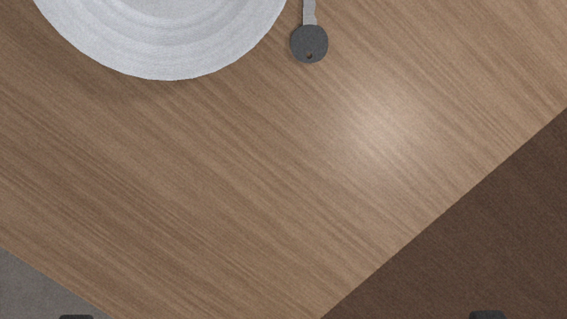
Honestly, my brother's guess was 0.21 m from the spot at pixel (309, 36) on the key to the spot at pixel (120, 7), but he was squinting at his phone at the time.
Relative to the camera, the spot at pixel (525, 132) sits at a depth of 0.302 m.
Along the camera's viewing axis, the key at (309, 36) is 0.276 m out.
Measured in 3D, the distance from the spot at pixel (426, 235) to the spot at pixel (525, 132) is 1.118 m.
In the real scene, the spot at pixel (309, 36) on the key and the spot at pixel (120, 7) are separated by 0.116 m, point to point.
